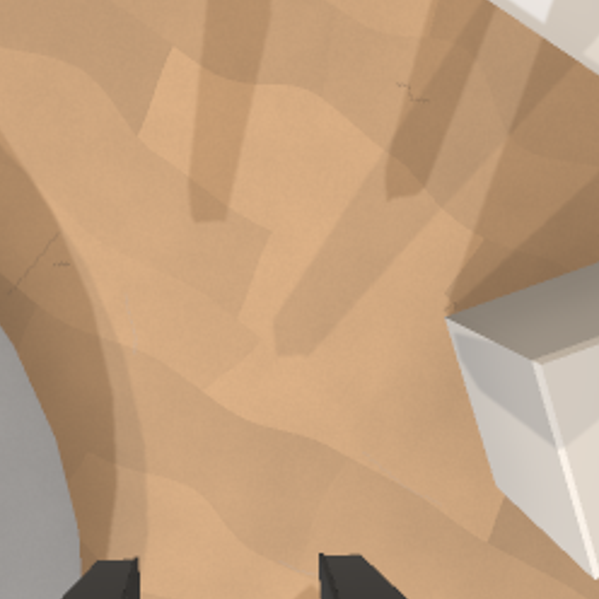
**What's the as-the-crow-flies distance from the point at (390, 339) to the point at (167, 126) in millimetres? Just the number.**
68

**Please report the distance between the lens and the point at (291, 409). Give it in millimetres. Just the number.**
167

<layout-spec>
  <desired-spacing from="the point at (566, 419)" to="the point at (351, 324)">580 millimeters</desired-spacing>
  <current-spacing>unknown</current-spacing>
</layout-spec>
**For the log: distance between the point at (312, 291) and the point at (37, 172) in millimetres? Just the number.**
65

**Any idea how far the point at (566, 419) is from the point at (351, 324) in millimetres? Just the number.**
51

